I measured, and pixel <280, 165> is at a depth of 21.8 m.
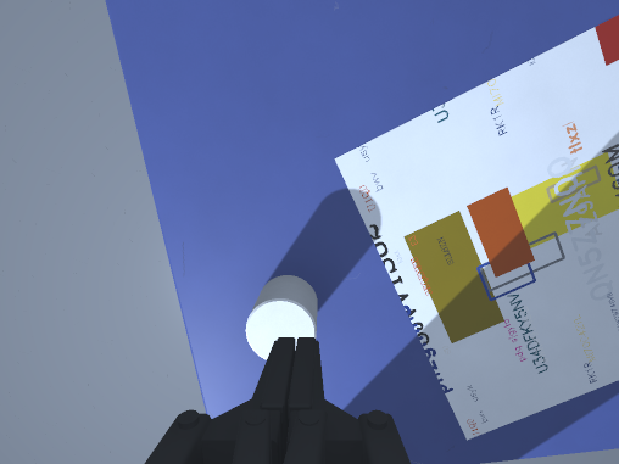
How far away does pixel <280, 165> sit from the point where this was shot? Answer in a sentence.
21.8 m can't be right. It looks like about 21.8 cm.
